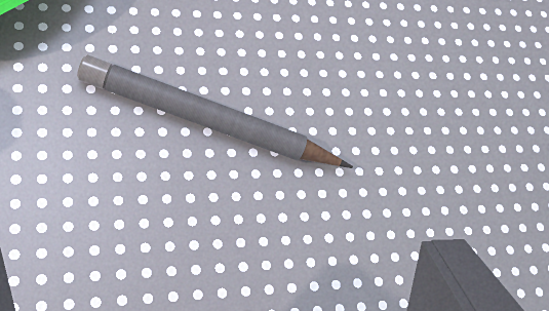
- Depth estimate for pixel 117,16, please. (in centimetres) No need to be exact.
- It's about 23cm away.
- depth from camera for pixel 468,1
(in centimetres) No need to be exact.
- The camera is 30cm from pixel 468,1.
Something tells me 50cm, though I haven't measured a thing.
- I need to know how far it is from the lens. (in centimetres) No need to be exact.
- Looks like 30cm.
